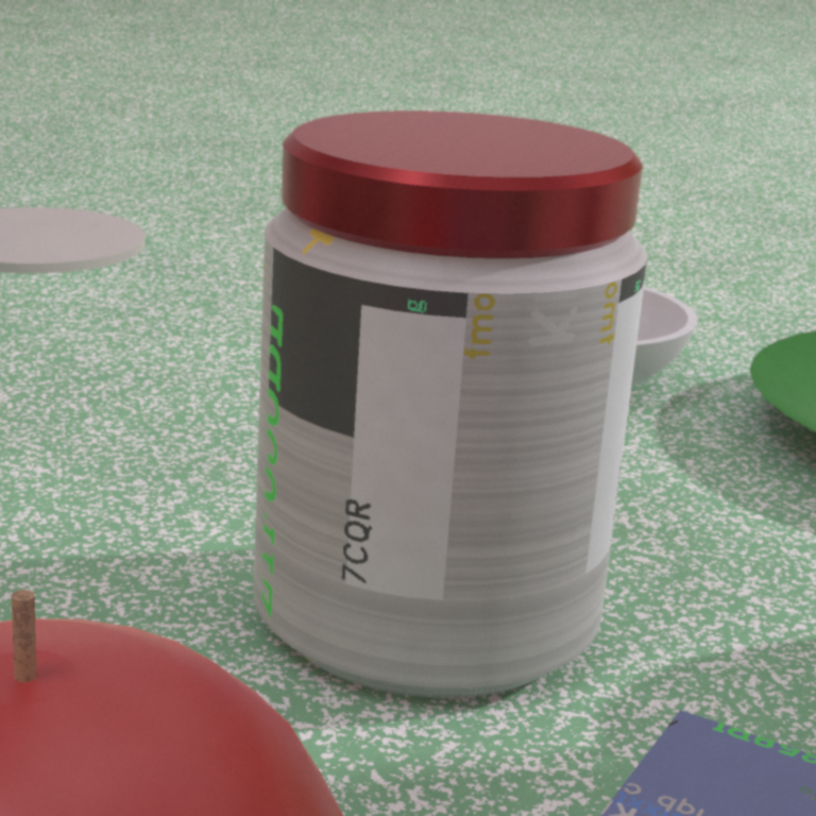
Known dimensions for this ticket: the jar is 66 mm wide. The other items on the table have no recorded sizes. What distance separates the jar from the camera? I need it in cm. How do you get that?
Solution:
Physical size = 6.6 cm (given)
Edge pixels: (260, 394), (627, 414)
Size in the image = sqrt((627 - 260)^2 + (414 - 394)^2) = 368 px
Focal length ≈ 1480 px
Depth = focal length * physical size / size in the image = 1480 * 6.6 / 368 = 26.5 cm
